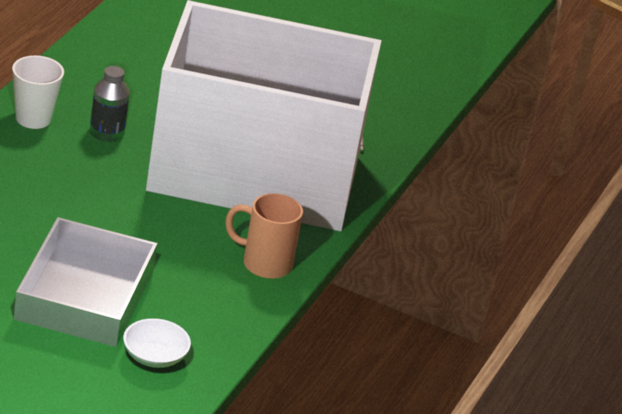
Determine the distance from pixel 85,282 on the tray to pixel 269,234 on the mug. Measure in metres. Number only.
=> 0.27
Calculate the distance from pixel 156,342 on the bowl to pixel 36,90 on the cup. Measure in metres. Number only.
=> 0.53
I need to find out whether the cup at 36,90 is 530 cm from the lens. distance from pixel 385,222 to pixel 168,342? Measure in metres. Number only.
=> 1.41
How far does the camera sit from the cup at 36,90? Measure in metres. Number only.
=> 3.69
